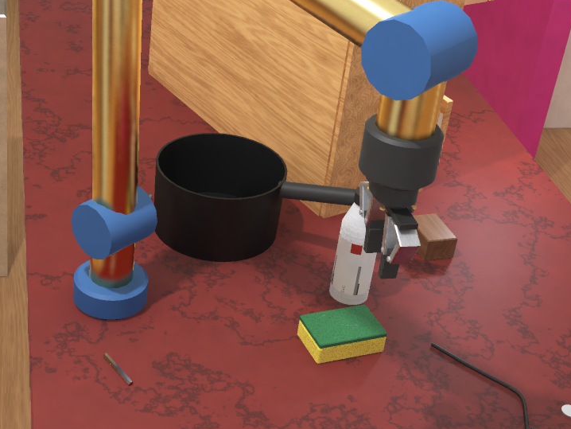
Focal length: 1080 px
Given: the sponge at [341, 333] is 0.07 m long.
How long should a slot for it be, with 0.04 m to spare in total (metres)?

0.11 m

